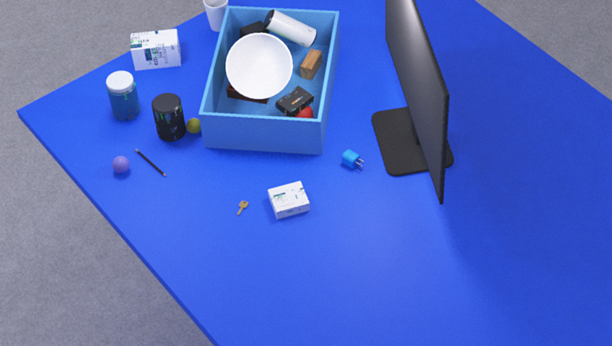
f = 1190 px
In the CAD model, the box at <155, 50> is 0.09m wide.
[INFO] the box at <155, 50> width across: 0.09m.
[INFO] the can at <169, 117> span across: 0.05m.
